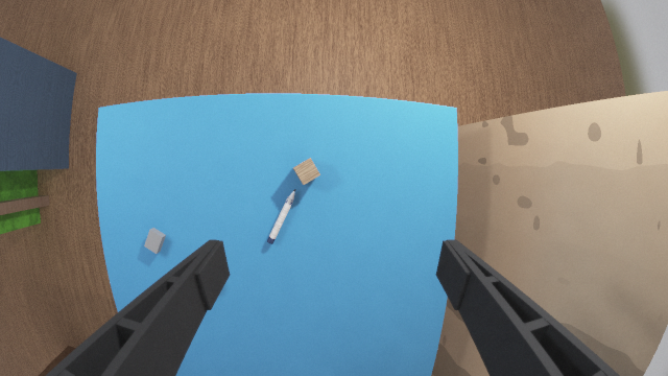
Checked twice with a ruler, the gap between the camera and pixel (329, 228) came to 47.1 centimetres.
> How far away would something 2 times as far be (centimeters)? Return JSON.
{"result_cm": 94.2}
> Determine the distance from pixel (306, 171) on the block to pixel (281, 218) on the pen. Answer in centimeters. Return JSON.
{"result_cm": 9.1}
